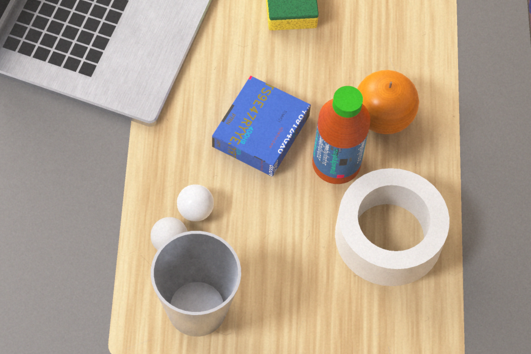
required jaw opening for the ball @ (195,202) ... 4 cm
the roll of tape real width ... 11 cm
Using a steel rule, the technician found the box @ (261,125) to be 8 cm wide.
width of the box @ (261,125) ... 8 cm
